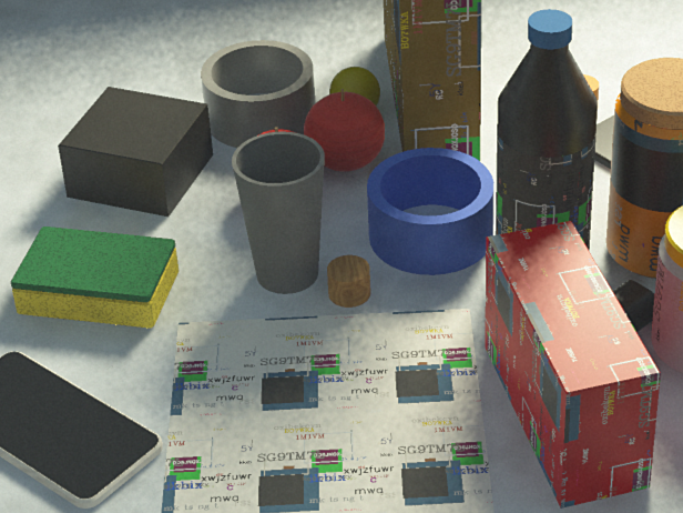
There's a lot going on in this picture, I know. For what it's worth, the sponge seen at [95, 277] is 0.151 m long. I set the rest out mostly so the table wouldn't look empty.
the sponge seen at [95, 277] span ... 0.151 m
